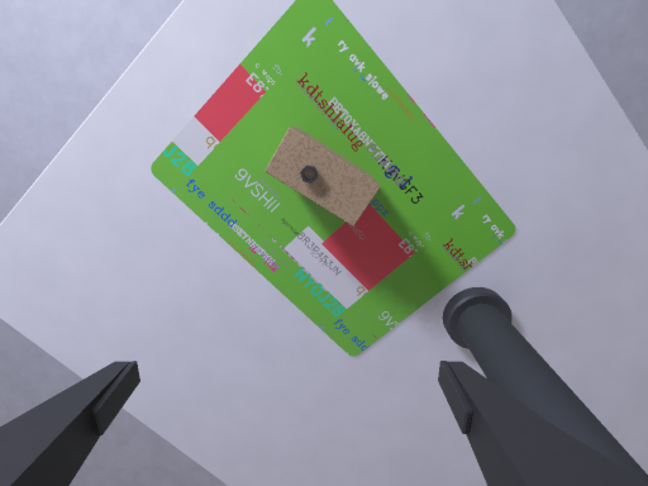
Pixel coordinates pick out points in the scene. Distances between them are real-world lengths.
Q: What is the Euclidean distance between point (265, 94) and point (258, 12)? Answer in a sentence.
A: The direct distance between point (265, 94) and point (258, 12) works out to 8.5 cm.
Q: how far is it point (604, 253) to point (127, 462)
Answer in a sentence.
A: Taking depth into account, point (604, 253) and point (127, 462) are 191.9 cm apart.
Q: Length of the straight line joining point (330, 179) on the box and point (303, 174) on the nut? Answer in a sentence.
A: From point (330, 179) on the box to point (303, 174) on the nut it is 3 cm.
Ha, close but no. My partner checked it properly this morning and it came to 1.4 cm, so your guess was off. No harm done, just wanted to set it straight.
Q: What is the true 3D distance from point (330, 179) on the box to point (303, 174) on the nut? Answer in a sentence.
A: The direct distance between point (330, 179) on the box and point (303, 174) on the nut works out to 1.4 cm.
